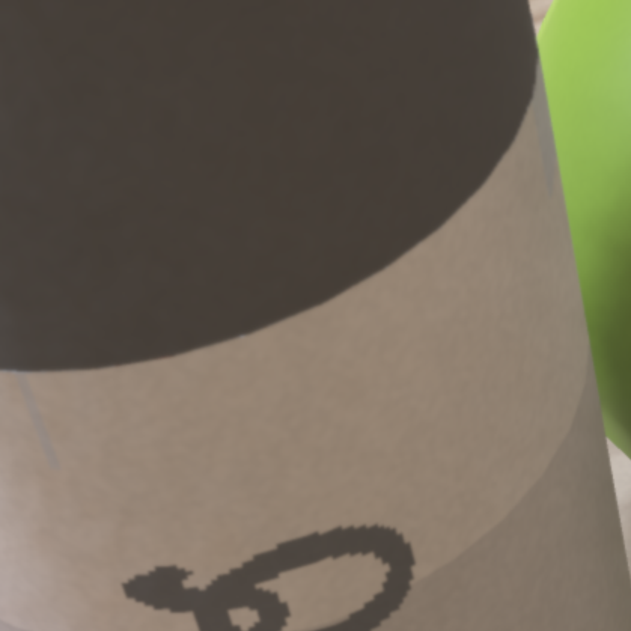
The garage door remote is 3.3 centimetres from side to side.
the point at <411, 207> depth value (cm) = 14.1
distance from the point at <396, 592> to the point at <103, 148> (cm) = 4.3
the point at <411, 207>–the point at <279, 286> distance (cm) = 1
